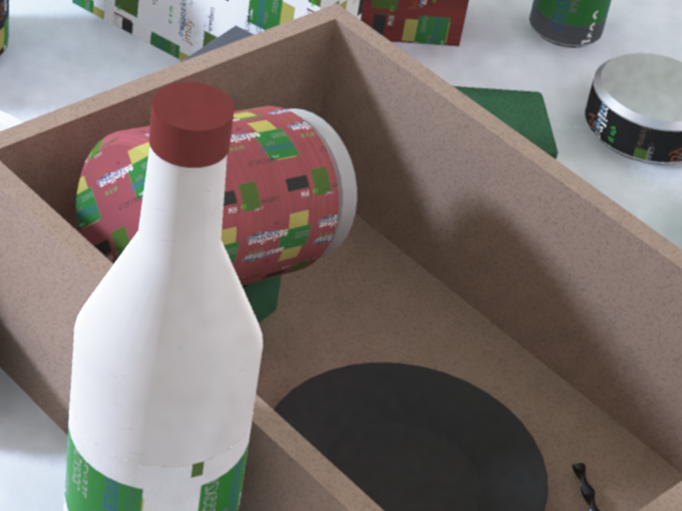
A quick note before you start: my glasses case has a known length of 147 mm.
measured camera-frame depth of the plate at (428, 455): 961 mm
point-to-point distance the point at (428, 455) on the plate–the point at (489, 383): 73 mm
